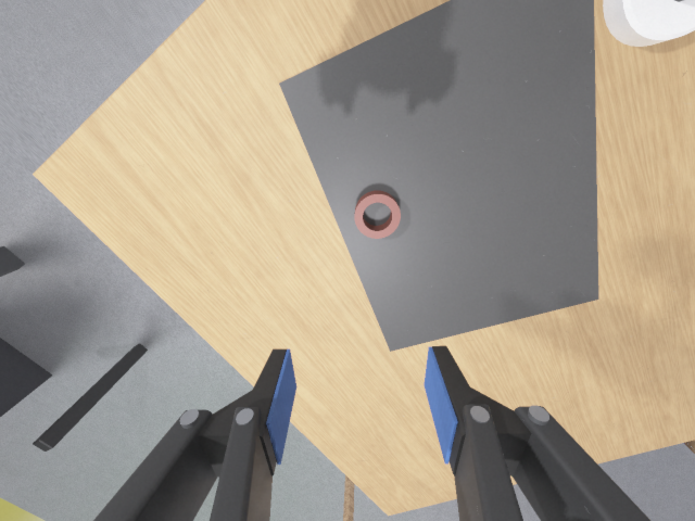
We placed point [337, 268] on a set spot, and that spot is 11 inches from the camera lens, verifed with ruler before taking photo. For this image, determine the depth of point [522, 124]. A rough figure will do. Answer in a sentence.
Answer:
The camera sees point [522, 124] at a depth of 8 inches.
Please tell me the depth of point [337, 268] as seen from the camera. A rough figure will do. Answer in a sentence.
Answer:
The depth of point [337, 268] is 11 inches.
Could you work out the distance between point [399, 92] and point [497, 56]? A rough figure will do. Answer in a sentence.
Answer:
As the crow flies, point [399, 92] to point [497, 56] is 3 inches.
